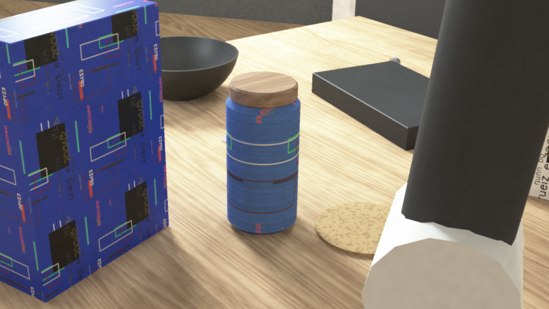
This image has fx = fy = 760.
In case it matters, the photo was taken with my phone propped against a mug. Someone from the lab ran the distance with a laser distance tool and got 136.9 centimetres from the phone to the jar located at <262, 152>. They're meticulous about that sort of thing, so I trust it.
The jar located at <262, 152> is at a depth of 136.9 centimetres.
